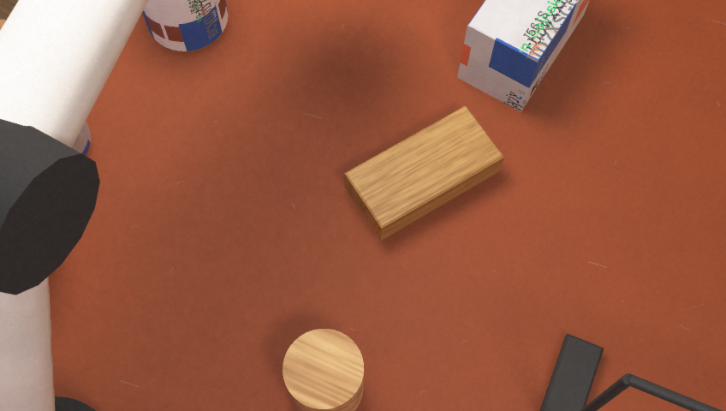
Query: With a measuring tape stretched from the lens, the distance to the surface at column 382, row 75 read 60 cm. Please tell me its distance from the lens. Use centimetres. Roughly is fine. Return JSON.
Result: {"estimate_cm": 60}
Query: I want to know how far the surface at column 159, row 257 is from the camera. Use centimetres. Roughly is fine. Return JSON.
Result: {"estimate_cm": 55}
